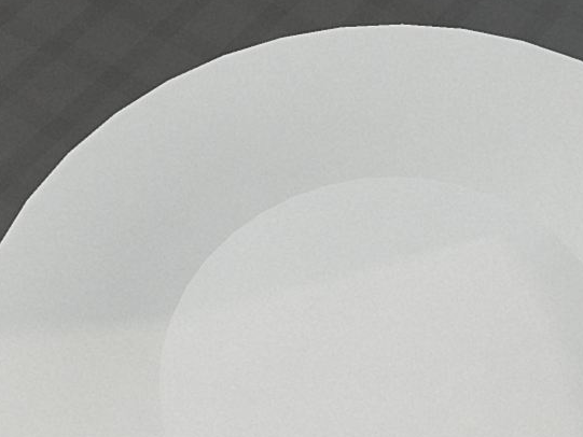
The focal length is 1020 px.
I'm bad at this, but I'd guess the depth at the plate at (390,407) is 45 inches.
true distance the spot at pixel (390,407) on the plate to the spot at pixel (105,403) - 3.1 inches.
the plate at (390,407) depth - 11.2 inches.
